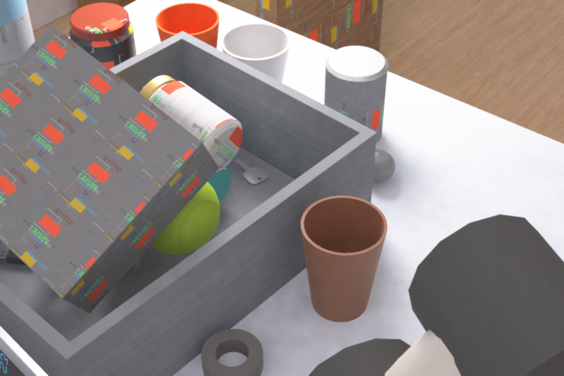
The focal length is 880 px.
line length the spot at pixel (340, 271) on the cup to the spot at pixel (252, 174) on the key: 260 millimetres
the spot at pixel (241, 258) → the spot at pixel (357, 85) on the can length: 293 millimetres
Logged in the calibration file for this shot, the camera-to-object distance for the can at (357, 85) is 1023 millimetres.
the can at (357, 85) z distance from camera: 1023 millimetres
